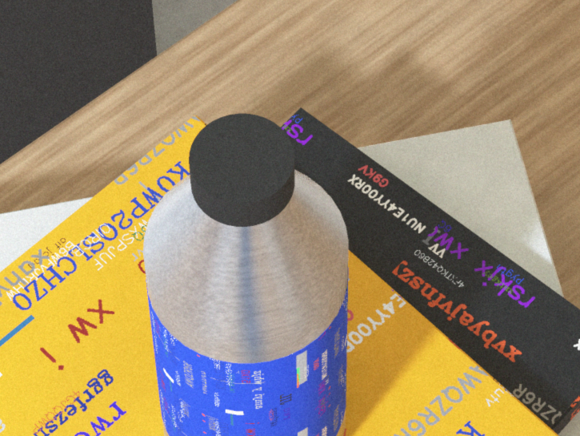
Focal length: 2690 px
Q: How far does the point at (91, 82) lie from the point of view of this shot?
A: ~179.7cm
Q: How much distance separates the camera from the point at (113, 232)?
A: ~94.1cm
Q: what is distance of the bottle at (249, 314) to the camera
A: ~78.5cm
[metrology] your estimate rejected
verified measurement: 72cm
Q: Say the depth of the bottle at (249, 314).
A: 72cm
